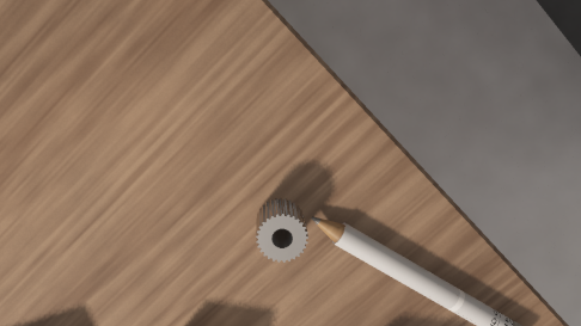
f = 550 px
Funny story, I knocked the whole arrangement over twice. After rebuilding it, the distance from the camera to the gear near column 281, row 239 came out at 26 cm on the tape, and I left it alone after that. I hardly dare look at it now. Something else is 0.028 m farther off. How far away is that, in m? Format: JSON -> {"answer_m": 0.288}
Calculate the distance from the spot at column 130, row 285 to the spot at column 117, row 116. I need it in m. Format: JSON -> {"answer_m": 0.087}
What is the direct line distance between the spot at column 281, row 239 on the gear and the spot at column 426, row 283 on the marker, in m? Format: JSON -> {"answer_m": 0.075}
